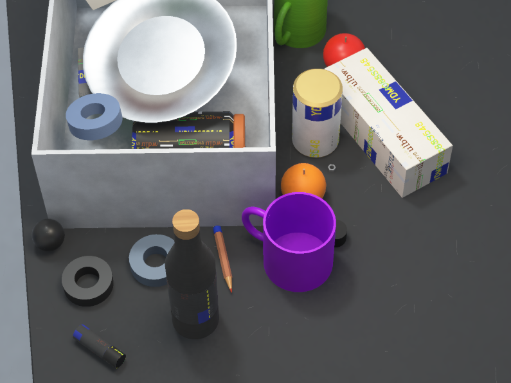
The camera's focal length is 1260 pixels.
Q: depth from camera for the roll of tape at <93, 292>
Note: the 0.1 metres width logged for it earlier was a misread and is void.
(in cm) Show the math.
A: Physical span ≈ 6.4 cm
Endpoints: (63, 287), (112, 274)
Span in pixels = √((112 − 63)² + (287 − 274)²) = 51 px
Depth = focal length × physical span / span in pixels = 1260 × 6.4 / 51 = 158.1 cm
